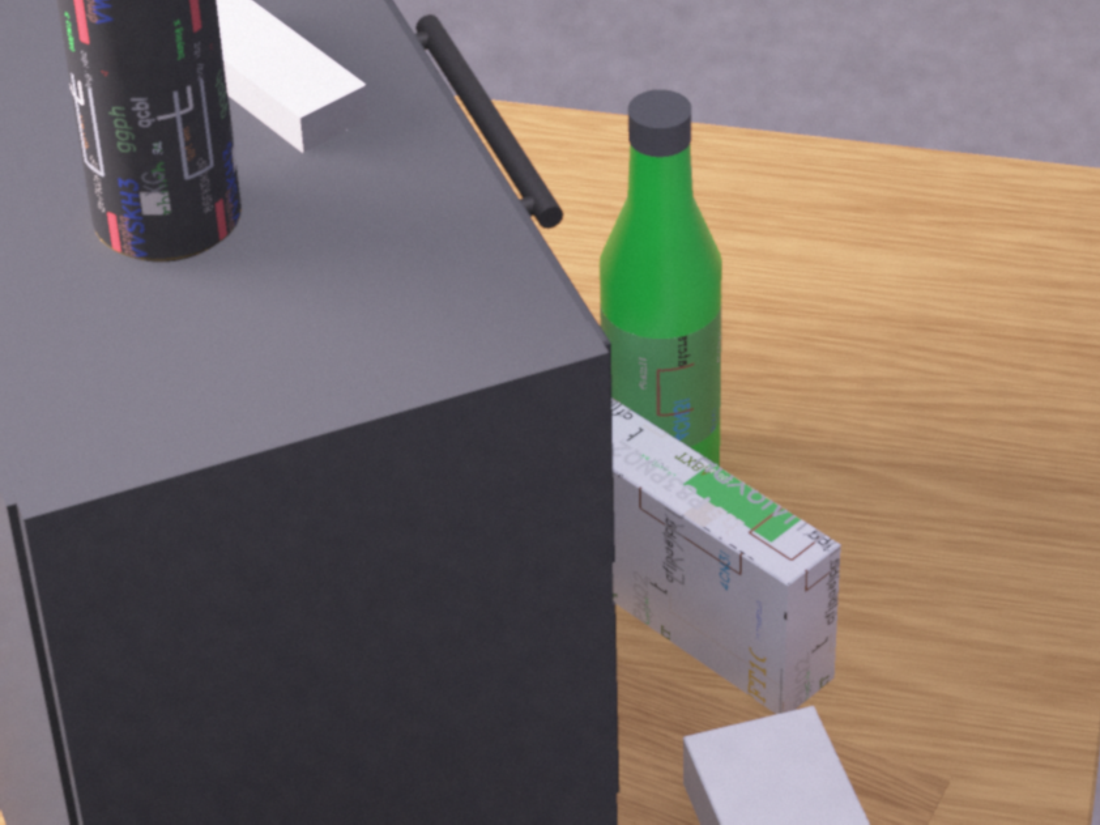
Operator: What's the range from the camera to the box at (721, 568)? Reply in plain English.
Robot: Close to 1478 millimetres.
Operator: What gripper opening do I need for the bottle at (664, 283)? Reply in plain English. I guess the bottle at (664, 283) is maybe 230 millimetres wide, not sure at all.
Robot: It's about 59 millimetres across.
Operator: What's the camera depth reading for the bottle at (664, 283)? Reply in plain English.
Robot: It's 1519 millimetres away.
